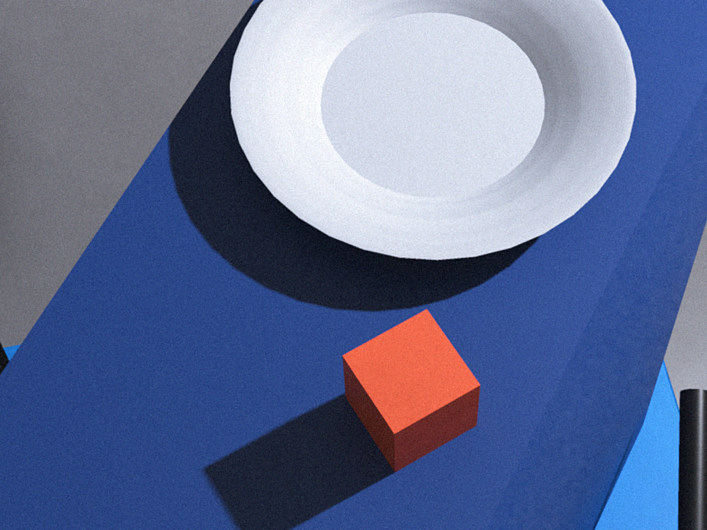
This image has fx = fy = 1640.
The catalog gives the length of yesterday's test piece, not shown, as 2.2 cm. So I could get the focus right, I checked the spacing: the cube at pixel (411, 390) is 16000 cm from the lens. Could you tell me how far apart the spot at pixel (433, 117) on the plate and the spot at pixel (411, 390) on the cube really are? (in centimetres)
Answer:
13.6 cm.
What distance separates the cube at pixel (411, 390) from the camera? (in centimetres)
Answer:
I think there's been a mix-up: it looks like 55.7 cm, not 16000 cm.
